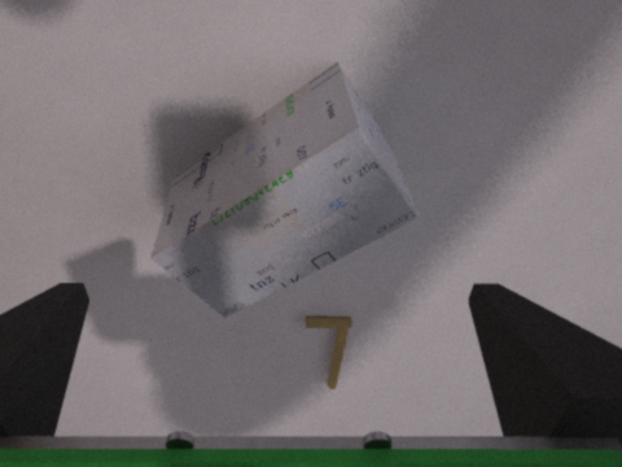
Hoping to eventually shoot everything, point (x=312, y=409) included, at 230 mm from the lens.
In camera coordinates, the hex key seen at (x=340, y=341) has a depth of 257 mm.
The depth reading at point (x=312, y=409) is 311 mm.
